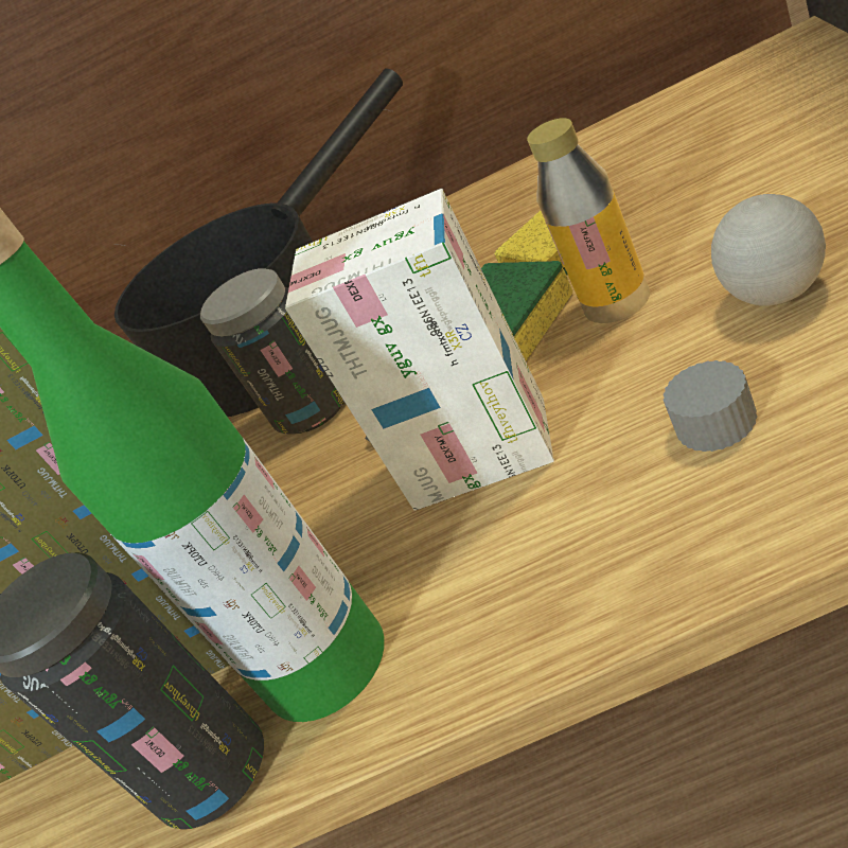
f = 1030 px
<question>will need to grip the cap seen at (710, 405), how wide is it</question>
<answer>roughly 4.6 centimeters</answer>
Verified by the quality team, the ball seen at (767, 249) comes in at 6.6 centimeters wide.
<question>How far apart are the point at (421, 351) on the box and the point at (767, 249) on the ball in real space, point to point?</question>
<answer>roughly 21.5 centimeters</answer>
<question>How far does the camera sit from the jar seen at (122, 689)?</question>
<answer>roughly 46.4 centimeters</answer>
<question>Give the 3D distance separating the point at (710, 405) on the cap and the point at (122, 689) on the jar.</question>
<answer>roughly 33.3 centimeters</answer>
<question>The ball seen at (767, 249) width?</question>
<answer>6.6 centimeters</answer>
